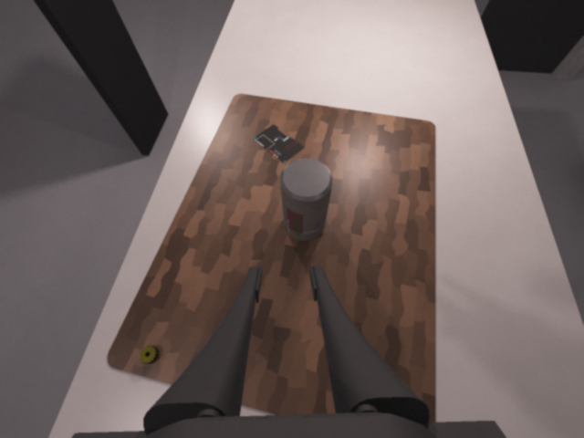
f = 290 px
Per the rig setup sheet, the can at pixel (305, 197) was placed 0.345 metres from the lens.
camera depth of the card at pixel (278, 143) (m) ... 0.547
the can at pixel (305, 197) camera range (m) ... 0.345
